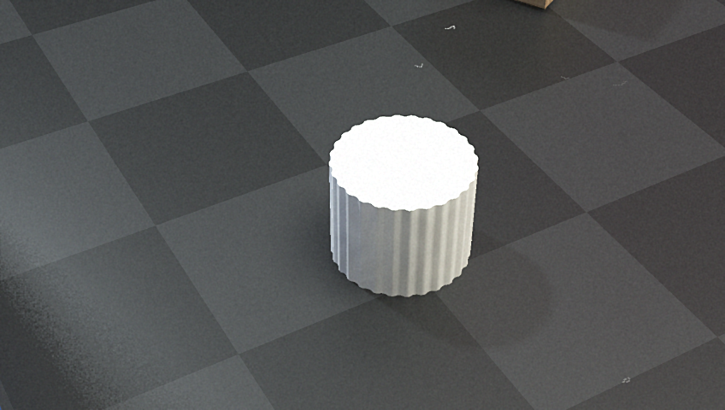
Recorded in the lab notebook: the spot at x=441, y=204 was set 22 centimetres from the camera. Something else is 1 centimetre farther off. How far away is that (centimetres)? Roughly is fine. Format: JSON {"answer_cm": 23}
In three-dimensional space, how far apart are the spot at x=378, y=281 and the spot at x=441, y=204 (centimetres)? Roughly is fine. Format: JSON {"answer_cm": 2}
